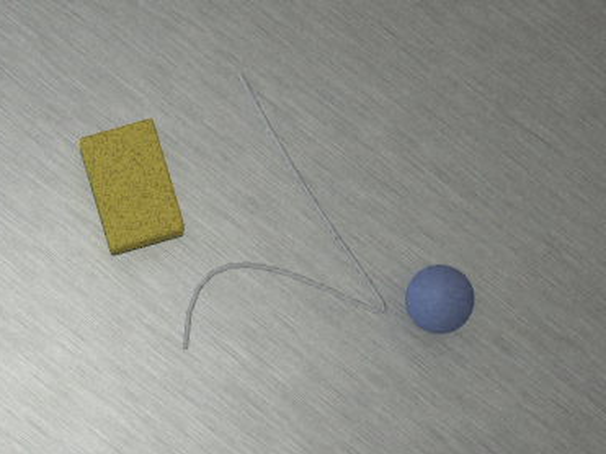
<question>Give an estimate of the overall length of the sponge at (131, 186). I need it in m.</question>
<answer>0.1 m.</answer>
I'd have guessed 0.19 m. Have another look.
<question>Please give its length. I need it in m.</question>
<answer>0.1 m.</answer>
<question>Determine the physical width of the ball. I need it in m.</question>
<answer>0.06 m.</answer>
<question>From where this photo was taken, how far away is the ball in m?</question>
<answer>2.86 m.</answer>
